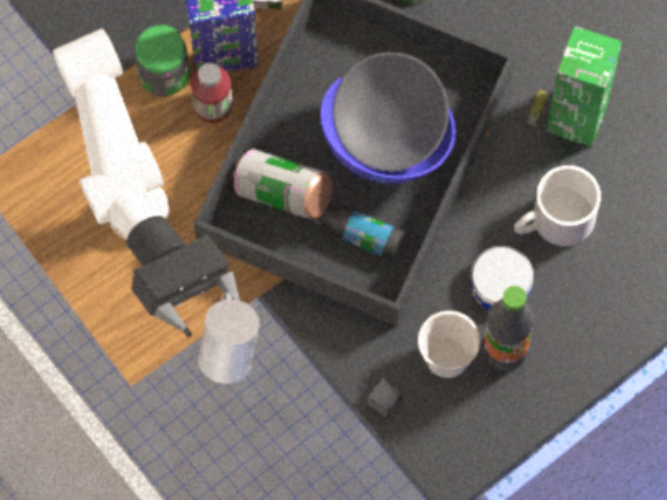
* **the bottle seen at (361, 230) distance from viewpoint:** 4 meters
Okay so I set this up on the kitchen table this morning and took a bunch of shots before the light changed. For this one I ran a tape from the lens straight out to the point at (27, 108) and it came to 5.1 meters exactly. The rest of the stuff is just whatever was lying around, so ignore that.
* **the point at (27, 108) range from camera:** 5.1 meters
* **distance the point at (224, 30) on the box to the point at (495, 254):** 0.5 meters
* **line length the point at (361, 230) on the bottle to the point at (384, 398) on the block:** 0.2 meters
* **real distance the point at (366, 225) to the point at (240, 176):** 0.2 meters
